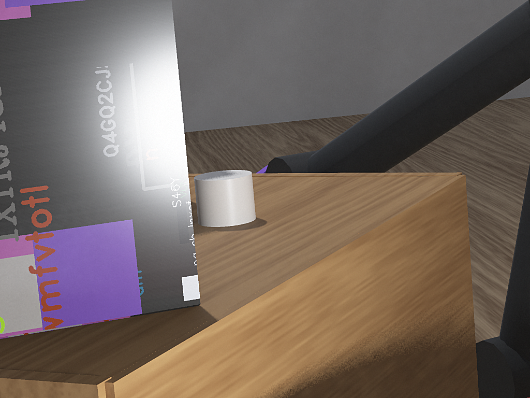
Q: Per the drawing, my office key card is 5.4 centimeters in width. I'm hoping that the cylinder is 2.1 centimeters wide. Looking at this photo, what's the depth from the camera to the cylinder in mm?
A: Around 708 millimeters.
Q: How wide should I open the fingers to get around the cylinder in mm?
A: Around 29 millimeters.
